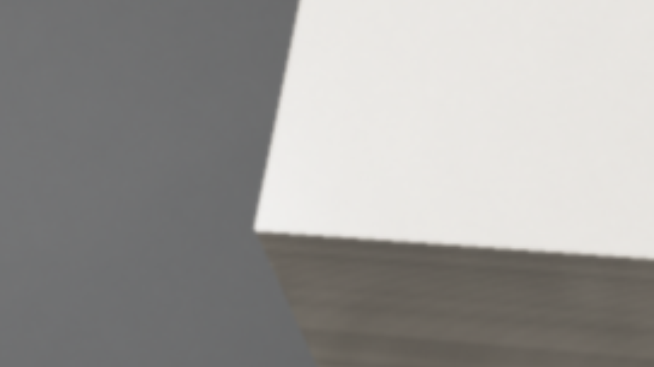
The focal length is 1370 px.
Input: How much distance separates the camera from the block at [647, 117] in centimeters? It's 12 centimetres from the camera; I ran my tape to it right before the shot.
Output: 12 cm
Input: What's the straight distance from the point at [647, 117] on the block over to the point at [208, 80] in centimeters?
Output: approximately 7.7 cm
